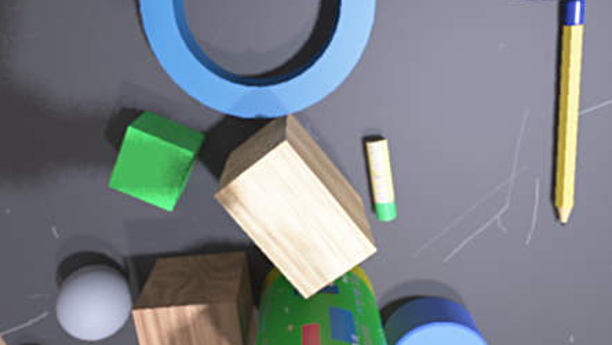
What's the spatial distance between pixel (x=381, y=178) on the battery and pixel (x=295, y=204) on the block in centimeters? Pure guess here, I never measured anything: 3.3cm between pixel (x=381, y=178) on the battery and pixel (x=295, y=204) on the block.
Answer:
6.7cm
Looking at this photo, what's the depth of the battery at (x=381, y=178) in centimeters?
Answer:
27.7cm
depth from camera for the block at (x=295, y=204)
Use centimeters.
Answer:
22.8cm
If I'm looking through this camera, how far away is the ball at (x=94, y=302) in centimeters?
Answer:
27.1cm
